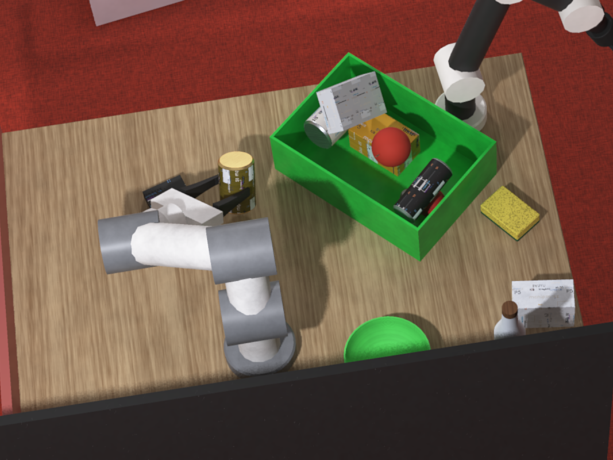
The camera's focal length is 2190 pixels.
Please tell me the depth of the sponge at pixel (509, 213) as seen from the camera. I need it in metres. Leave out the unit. 4.43
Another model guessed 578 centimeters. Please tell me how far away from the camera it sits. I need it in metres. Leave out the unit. 4.43
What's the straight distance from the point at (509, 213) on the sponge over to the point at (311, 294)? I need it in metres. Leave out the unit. 0.43
